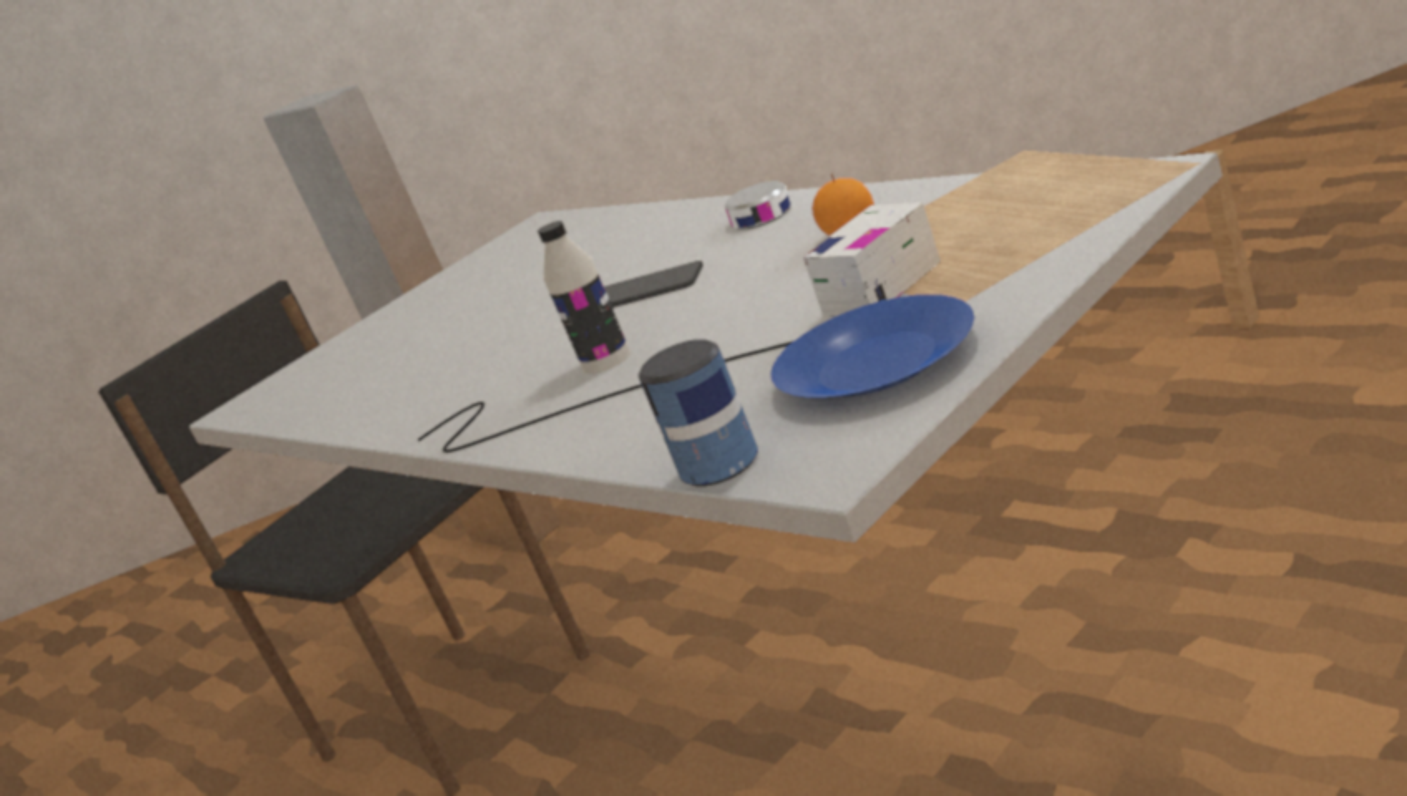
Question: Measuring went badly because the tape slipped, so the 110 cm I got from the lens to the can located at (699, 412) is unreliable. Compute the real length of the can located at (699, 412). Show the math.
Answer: Distance ≈ 119.2 cm
Endpoints: (672, 345), (726, 480)
Apparent size = √((726 − 672)² + (480 − 345)²) = 145 px
Focal length ≈ 1390 px
Real size = distance × apparent size ÷ focal length = 119.2 × 145 ÷ 1390 = 12.4 cm
